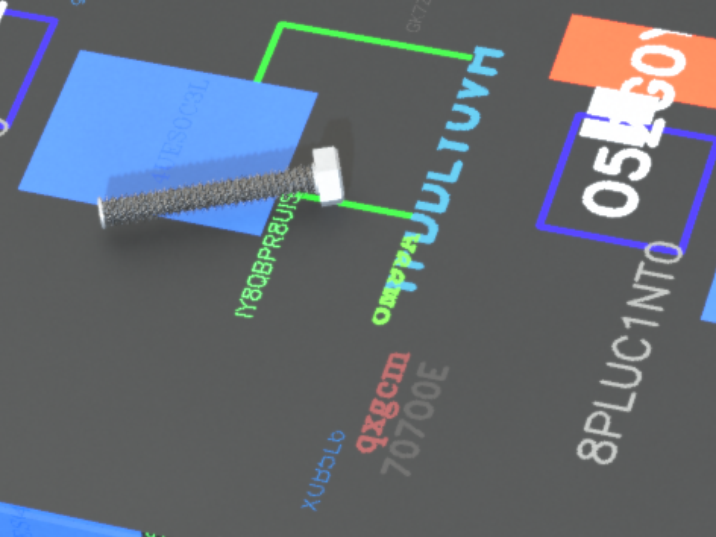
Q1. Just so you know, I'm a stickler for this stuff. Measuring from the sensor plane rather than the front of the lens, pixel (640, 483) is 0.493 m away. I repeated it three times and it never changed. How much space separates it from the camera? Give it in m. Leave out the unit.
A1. 0.493

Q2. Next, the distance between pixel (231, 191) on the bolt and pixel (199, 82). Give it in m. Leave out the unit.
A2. 0.021

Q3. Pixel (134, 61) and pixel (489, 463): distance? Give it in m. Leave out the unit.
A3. 0.074

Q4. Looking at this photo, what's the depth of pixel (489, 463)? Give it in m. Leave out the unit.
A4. 0.496

